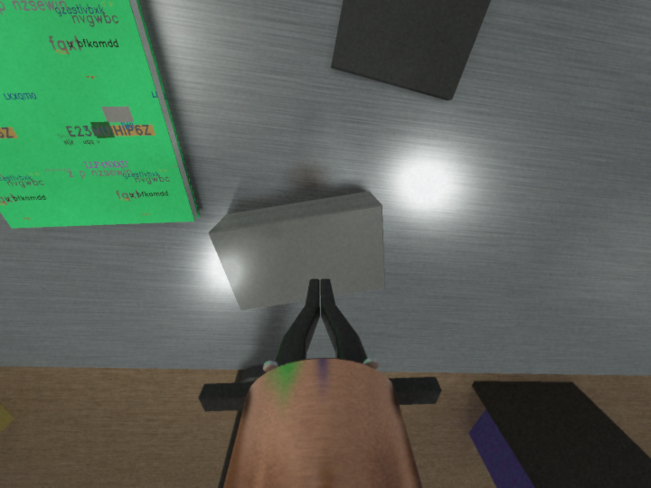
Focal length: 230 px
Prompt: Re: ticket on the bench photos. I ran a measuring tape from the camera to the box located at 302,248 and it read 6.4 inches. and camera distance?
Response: 6.4 inches

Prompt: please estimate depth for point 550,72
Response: approximately 6.1 inches

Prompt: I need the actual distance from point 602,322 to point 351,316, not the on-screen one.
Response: approximately 12 inches

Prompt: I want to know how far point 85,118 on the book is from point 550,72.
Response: approximately 12 inches

